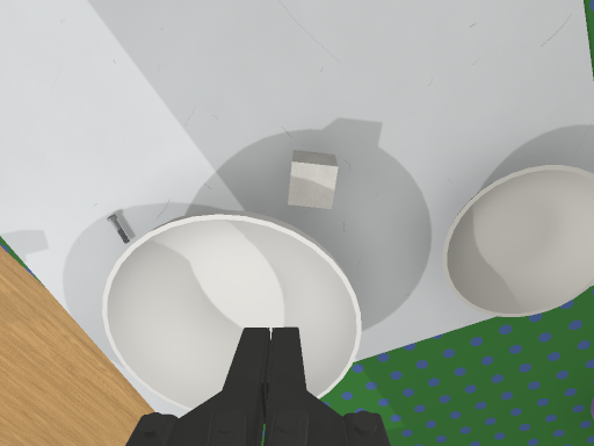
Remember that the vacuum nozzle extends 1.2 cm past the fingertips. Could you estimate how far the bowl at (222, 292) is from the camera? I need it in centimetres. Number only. 28.5
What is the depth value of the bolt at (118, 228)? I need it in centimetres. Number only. 26.3
